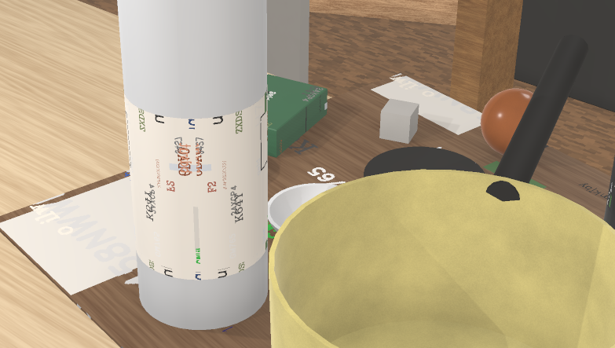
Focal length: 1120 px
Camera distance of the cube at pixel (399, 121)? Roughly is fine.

37 inches

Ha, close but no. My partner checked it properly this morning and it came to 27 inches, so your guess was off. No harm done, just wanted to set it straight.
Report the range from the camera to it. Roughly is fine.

27 inches

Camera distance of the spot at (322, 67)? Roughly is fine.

95 inches

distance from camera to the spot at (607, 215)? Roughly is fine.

23 inches

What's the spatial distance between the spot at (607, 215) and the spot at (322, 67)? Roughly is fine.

73 inches

